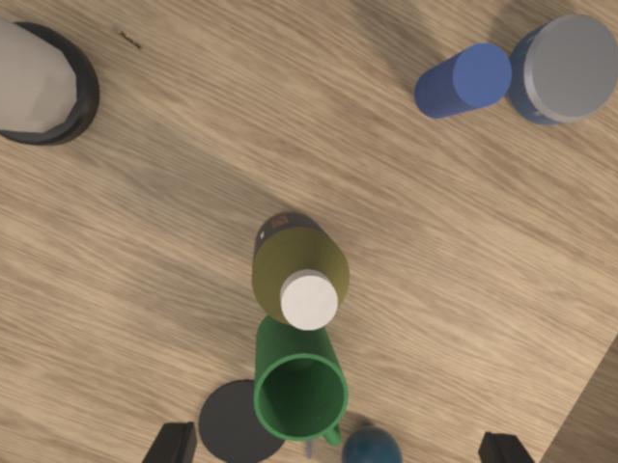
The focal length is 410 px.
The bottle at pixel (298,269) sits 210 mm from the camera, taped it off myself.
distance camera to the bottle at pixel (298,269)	210 mm
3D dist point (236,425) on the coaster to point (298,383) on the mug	73 mm
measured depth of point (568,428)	1067 mm
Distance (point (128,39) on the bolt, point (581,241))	400 mm
